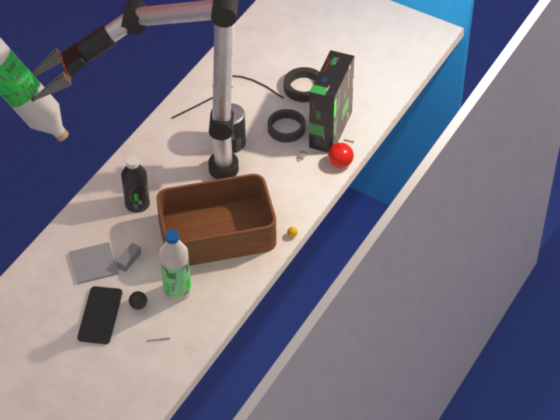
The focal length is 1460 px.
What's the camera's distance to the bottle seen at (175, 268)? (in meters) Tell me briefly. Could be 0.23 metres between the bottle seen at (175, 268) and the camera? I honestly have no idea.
The camera sees the bottle seen at (175, 268) at a depth of 3.24 metres.
